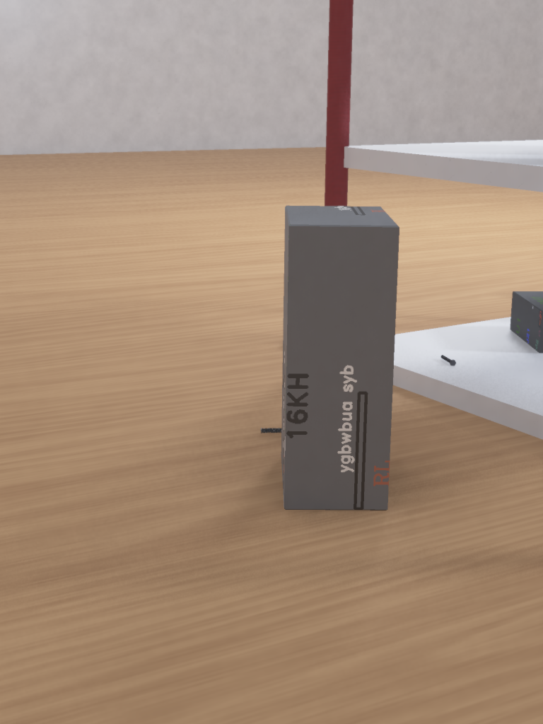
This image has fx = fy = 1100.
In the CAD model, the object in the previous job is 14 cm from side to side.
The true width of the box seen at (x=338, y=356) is 6 cm.
